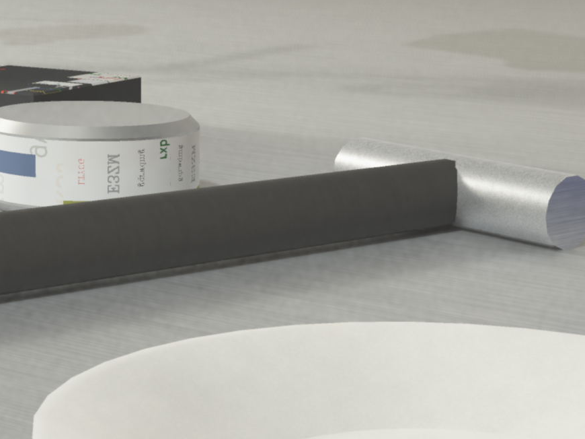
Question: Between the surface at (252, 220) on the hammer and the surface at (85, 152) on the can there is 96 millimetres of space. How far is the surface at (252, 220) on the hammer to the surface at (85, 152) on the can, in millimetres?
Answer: 96 millimetres, as you mentioned.

